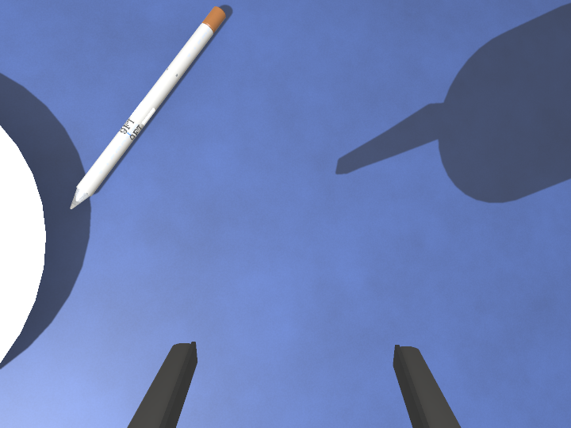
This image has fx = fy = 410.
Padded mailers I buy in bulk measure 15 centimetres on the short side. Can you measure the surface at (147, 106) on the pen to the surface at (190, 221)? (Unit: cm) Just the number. 6.9
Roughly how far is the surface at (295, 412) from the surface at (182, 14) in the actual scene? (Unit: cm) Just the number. 24.4
